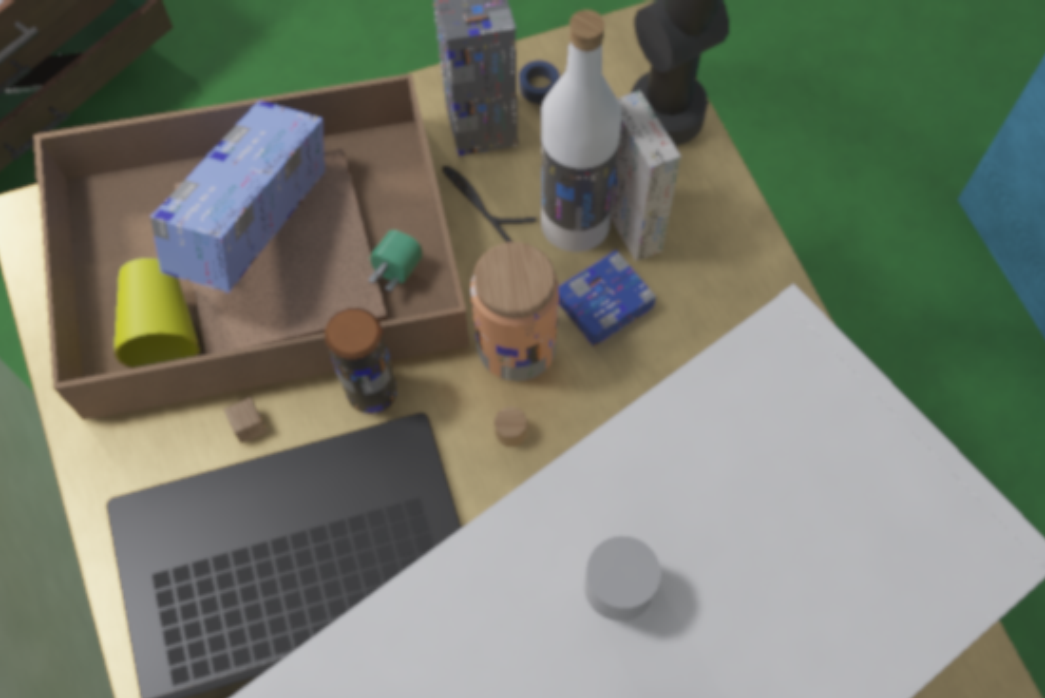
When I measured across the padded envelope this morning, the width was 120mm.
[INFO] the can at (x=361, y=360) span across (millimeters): 48
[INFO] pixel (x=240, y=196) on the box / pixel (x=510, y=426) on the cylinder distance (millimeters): 341
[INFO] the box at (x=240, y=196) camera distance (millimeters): 1064
